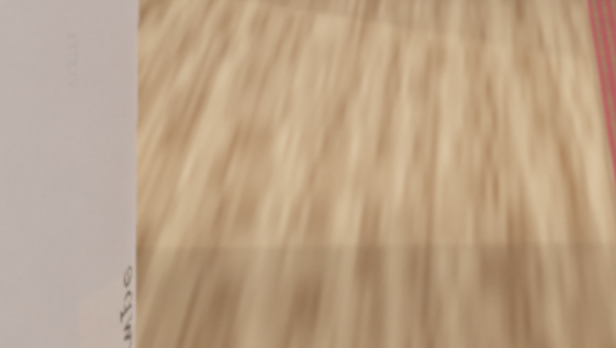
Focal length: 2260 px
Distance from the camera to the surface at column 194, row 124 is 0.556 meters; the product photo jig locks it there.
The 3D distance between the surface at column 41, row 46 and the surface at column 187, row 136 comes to 0.259 meters.
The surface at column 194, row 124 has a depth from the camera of 0.556 meters.
